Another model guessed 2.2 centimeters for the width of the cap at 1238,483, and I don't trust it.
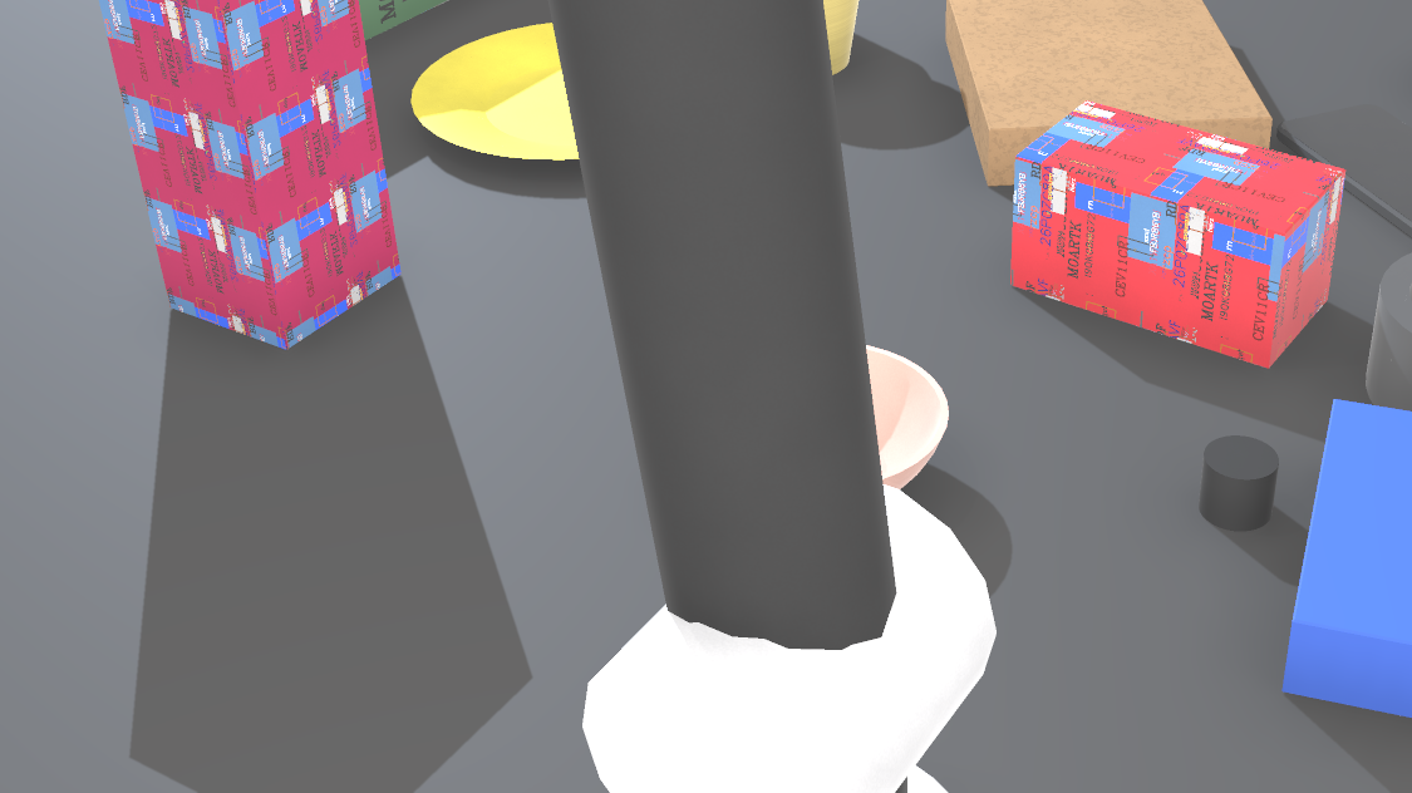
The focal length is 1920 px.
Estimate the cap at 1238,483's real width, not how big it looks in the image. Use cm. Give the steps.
Depth ≈ 75.1 cm
Edge pixels: (1201, 478), (1274, 488)
Size in pixels = √((1274 - 1201)² + (488 - 478)²) = 74 px
Actual size = depth · size in pixels / focal length = 75.1 · 74 / 1920 = 2.9 cm
